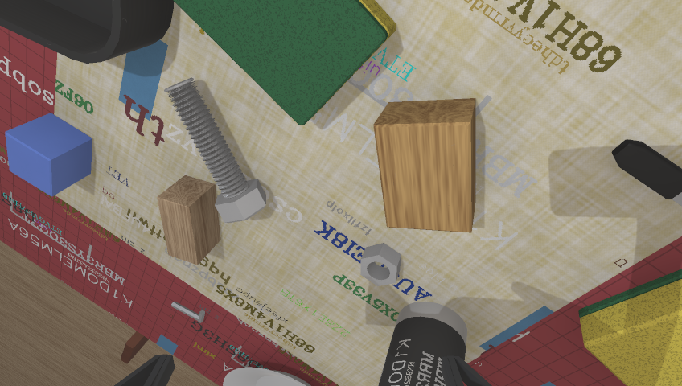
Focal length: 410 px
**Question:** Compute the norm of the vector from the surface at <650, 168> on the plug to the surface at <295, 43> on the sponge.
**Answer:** Looks like 18.2 cm.

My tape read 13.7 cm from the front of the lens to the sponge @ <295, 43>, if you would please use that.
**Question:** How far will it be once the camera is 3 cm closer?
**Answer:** It works out to 10.7 cm.

